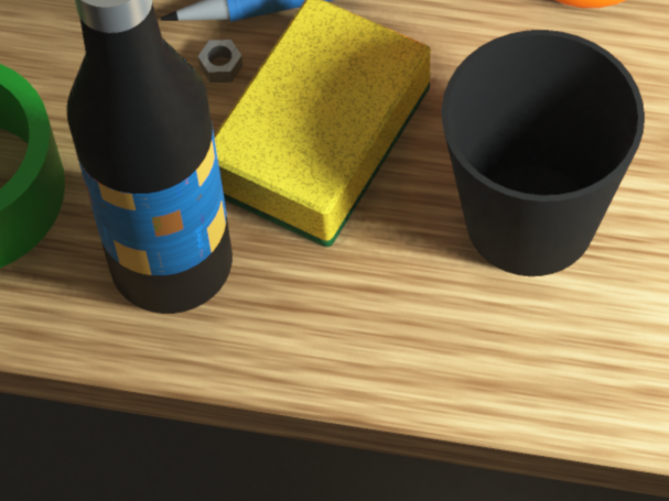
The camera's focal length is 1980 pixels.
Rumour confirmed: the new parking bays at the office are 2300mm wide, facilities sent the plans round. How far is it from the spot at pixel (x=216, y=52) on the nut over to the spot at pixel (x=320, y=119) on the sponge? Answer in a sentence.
The vector from the spot at pixel (x=216, y=52) on the nut to the spot at pixel (x=320, y=119) on the sponge has a length of 87mm.
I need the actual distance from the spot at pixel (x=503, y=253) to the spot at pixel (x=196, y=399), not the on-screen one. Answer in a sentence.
From the spot at pixel (x=503, y=253) to the spot at pixel (x=196, y=399) it is 159mm.
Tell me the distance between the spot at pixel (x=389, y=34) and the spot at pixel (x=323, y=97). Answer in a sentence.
Measured point to point, the spot at pixel (x=389, y=34) and the spot at pixel (x=323, y=97) are 48mm apart.
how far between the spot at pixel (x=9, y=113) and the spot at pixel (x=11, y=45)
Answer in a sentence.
The vector from the spot at pixel (x=9, y=113) to the spot at pixel (x=11, y=45) has a length of 59mm.
